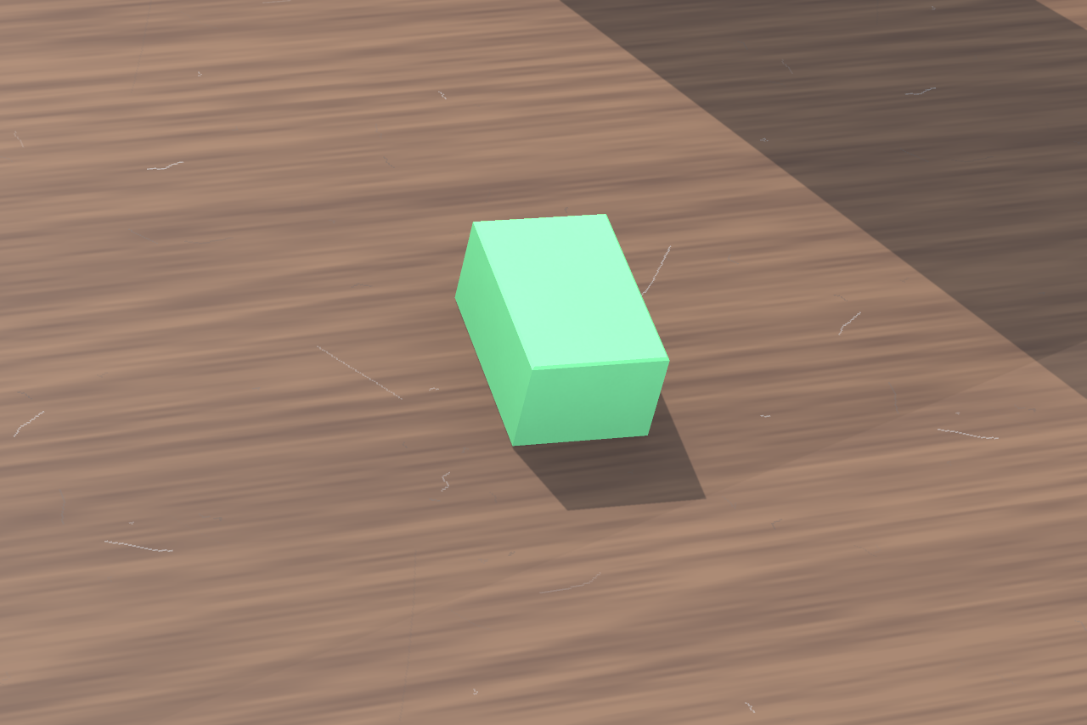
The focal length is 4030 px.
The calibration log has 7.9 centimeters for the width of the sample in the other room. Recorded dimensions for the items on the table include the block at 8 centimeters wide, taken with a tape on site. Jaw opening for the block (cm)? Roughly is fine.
8 centimeters
